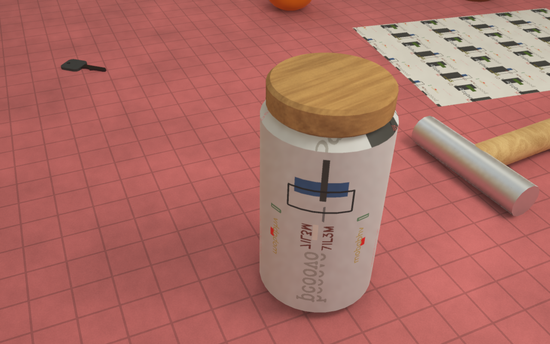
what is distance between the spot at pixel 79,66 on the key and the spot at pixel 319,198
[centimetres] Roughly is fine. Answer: about 41 centimeters
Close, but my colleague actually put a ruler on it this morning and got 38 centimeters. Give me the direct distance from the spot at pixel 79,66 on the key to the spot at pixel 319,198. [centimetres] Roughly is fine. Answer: 38 centimeters
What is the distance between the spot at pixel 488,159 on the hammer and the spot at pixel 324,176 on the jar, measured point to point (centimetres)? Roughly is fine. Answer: about 19 centimeters
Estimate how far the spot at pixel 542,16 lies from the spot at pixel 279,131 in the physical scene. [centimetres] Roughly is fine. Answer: about 58 centimeters
